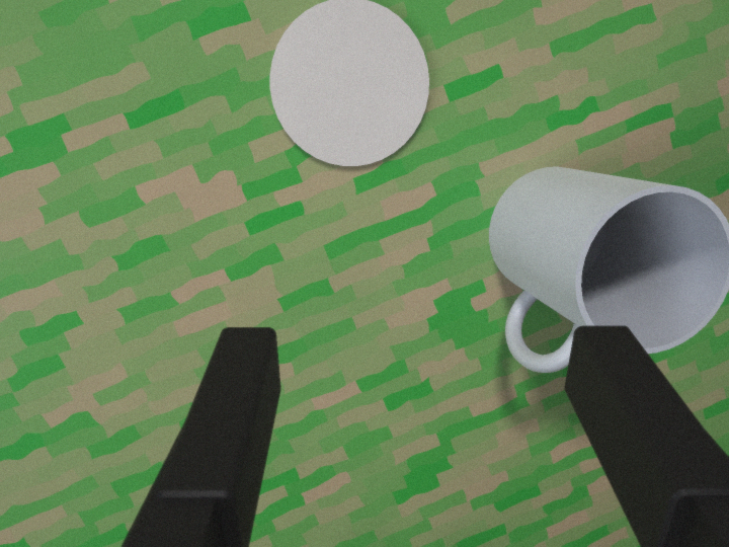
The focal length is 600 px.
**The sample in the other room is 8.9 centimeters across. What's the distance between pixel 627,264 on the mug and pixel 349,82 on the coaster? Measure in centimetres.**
20.4

